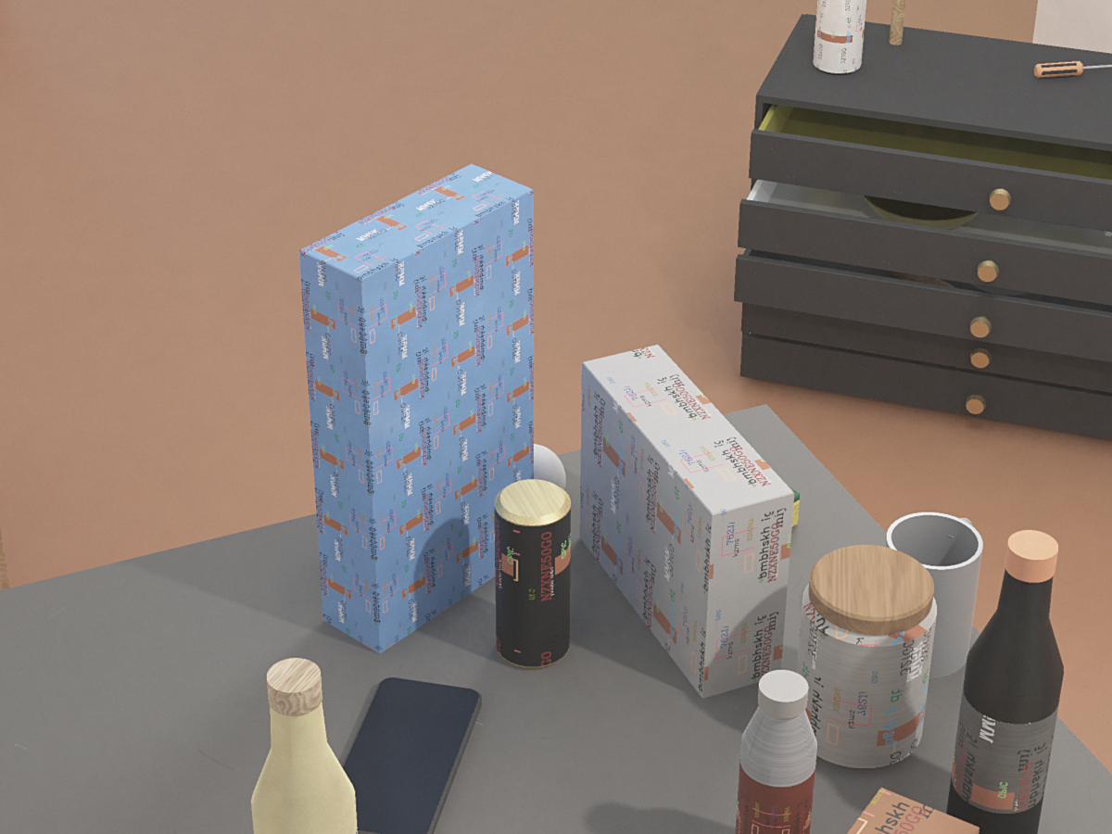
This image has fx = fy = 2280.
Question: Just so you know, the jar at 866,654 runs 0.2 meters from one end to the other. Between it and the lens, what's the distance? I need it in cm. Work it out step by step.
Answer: True size = 20.0 cm (given)
Opposite edges: (851, 768), (876, 546)
Size in pixels = √((876 − 851)² + (768 − 546)²) = 223 px
Depth = focal length × true size / size in pixels = 2280 × 20.0 / 223 = 204.5 cm
